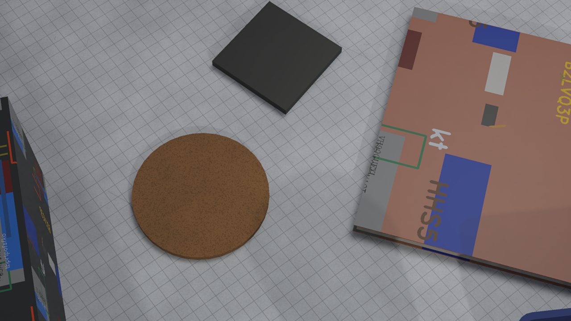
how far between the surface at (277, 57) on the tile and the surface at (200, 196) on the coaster 11.3 centimeters
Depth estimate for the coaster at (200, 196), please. 61.5 centimeters
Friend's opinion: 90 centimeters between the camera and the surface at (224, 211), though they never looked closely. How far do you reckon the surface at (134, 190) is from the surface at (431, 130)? 19.2 centimeters
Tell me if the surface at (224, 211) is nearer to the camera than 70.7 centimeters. Yes
